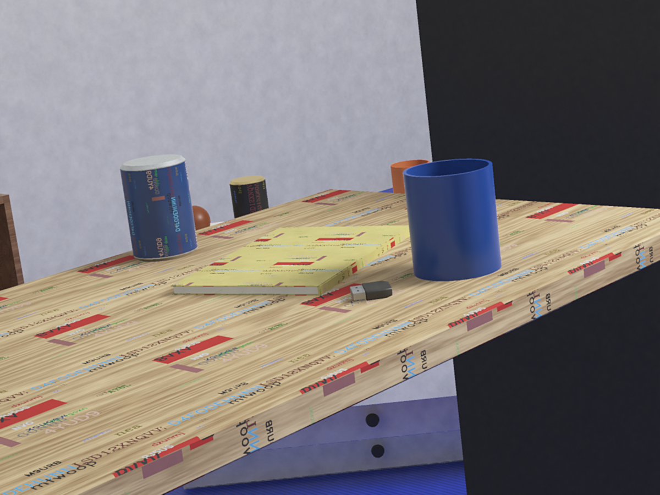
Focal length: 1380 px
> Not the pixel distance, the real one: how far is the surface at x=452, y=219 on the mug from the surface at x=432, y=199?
0.03 m
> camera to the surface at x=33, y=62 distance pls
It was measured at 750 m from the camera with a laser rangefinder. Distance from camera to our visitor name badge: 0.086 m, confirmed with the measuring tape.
Roughly 4.68 m. The 750 m figure must have the wrong number or unit.
